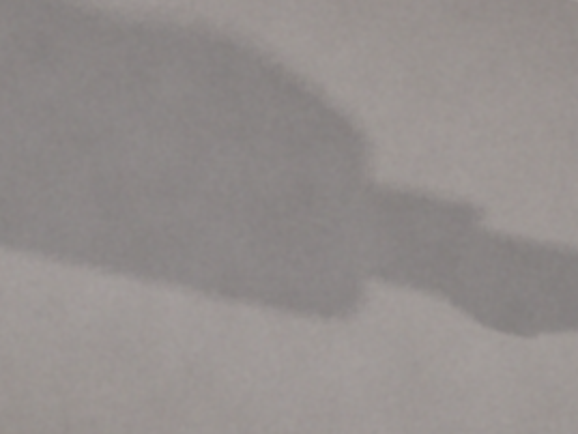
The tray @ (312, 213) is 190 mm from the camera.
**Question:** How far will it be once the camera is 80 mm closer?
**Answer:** 110 mm

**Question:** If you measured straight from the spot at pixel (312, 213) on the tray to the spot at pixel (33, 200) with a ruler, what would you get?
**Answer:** 63 mm

